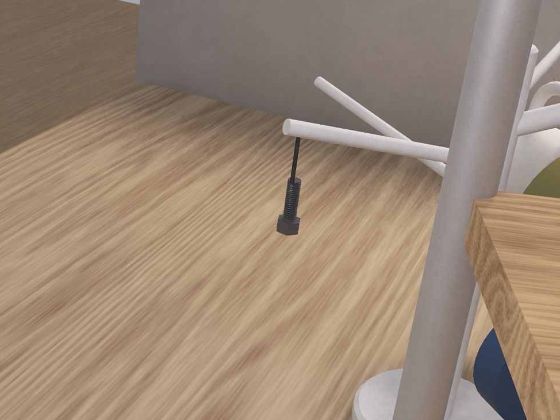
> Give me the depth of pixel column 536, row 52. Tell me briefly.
57.7 cm.
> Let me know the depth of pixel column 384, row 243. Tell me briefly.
Roughly 95.6 cm.
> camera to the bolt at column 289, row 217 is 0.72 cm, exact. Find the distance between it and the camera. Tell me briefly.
It looks closer to 57 cm, so I'd double-check that 0.72 cm.
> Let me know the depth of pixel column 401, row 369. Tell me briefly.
73.2 cm from the camera.
